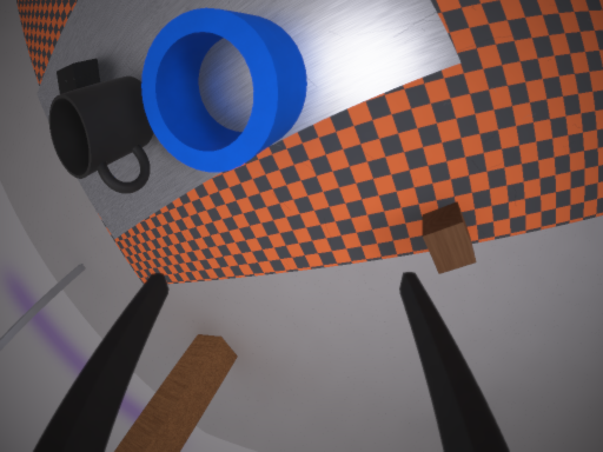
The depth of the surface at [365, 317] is 126 cm.
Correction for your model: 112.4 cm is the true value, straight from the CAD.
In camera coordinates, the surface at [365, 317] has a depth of 112.4 cm.
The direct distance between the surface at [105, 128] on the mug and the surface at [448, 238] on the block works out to 23.4 cm.
